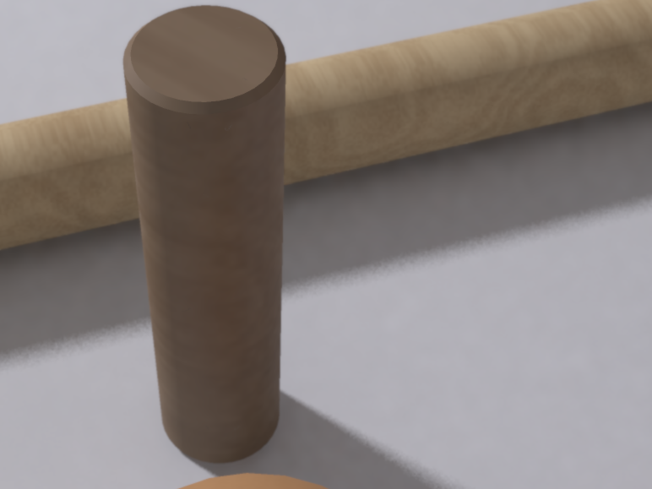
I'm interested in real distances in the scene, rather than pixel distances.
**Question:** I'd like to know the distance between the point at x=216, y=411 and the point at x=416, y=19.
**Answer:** about 14 centimeters

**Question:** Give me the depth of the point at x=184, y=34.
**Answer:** about 17 centimeters

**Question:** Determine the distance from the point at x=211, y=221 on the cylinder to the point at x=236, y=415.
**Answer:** about 5 centimeters

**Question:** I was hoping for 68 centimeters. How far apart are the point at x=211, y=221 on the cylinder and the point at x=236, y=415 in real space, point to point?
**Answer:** about 5 centimeters

